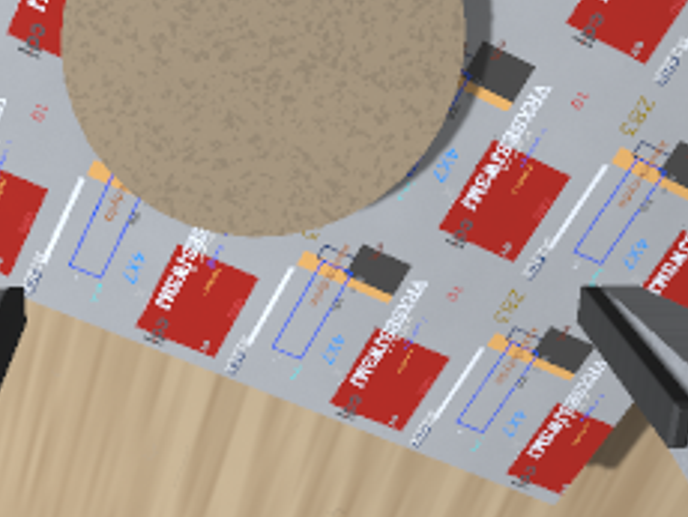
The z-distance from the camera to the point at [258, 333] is 262 mm.
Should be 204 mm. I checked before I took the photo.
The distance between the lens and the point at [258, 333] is 204 mm.
